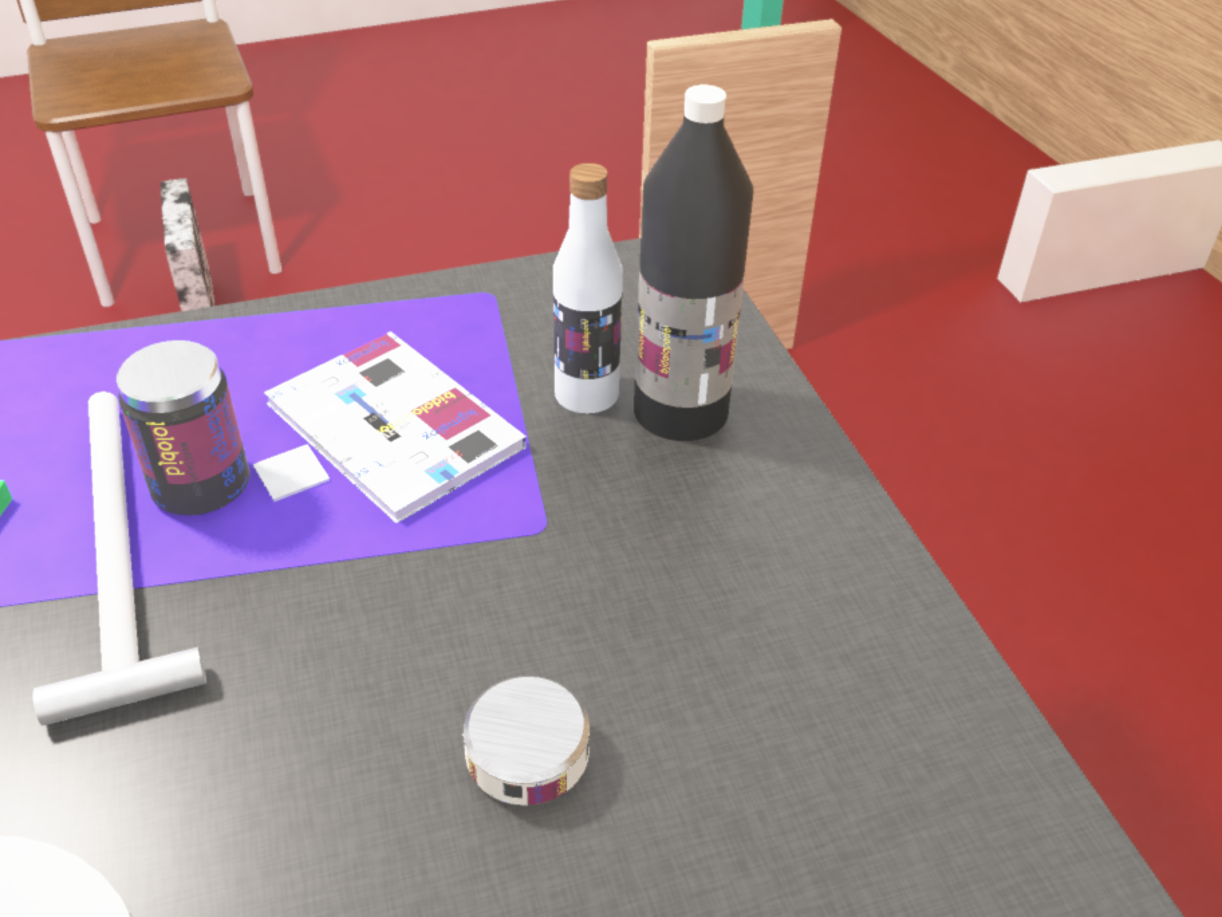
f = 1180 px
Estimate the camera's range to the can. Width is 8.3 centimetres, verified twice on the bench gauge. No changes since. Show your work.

True size ≈ 8.3 cm, as given
Endpoints: (464, 740), (588, 740)
Size in the image = 588 − 464 = 124 px
Distance from the camera = focal length × true size ÷ size in the image = 1180 × 8.3 ÷ 124 = 79.0 cm
